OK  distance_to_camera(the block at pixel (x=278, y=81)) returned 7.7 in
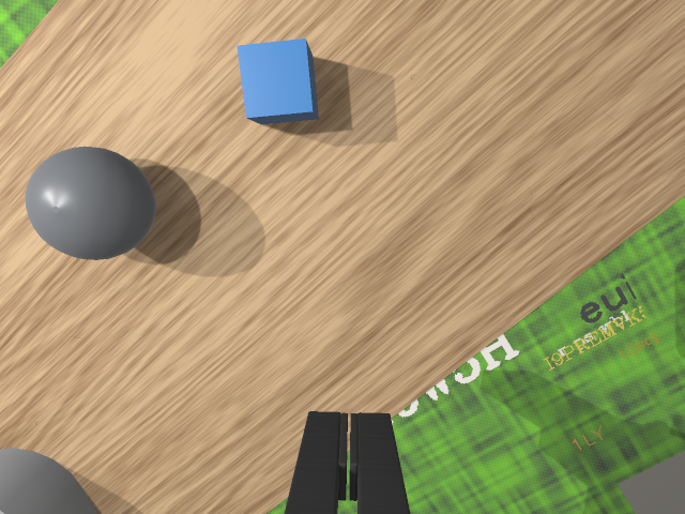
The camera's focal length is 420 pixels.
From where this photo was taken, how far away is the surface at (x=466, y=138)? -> 9 in.
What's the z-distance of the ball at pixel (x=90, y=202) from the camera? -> 7.4 in.
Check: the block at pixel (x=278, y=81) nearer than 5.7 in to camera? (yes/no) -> No.
